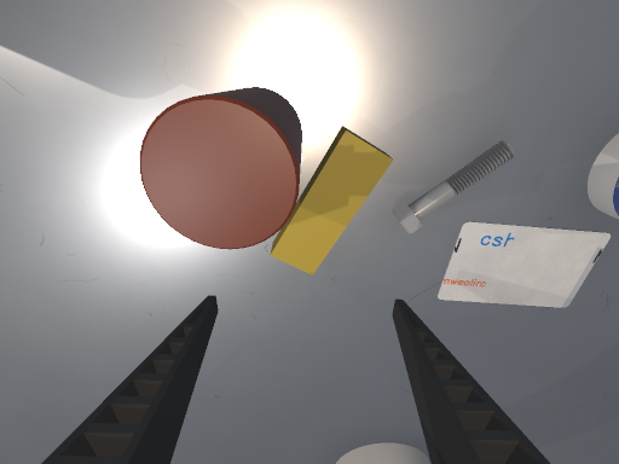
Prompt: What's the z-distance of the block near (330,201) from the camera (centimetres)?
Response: 14.5 cm

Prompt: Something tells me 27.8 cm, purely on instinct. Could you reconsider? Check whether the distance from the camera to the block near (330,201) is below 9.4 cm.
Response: no

